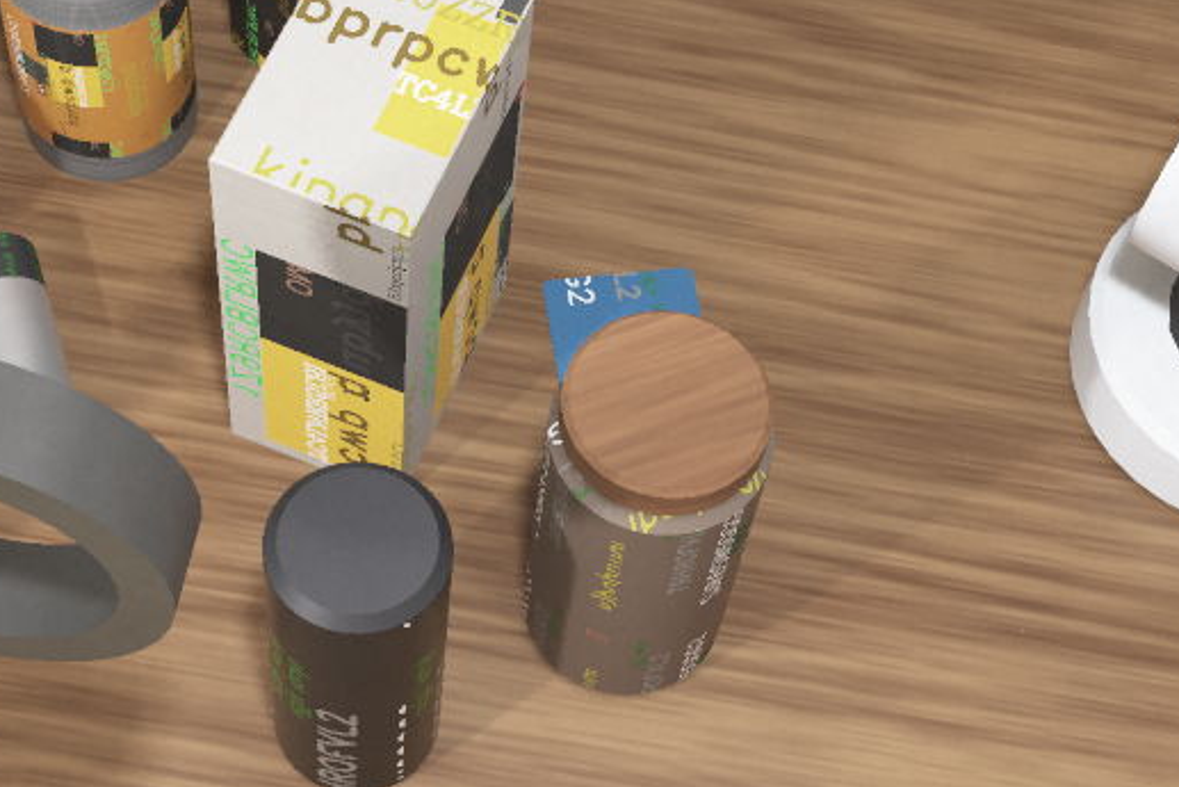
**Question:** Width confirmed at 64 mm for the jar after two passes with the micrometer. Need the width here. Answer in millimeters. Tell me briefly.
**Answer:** 64 mm wide.

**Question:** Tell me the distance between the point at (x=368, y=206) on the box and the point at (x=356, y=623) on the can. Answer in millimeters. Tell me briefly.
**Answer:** I get 119 mm.

